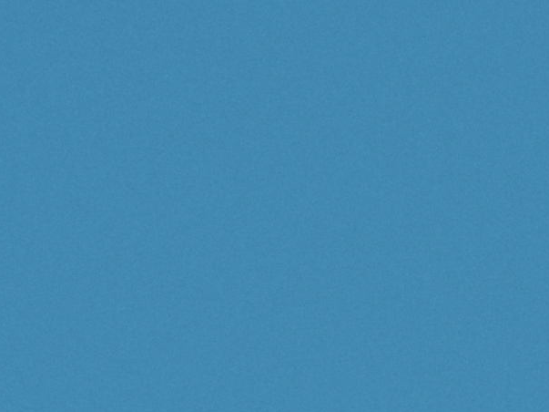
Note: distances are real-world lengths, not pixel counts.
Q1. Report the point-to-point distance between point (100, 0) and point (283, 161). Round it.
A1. approx 2 in

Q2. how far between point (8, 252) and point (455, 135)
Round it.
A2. Around 3 in.

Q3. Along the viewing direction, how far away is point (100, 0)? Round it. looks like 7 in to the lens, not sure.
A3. Close to 14 in.

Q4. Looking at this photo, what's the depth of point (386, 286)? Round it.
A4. 13 in.

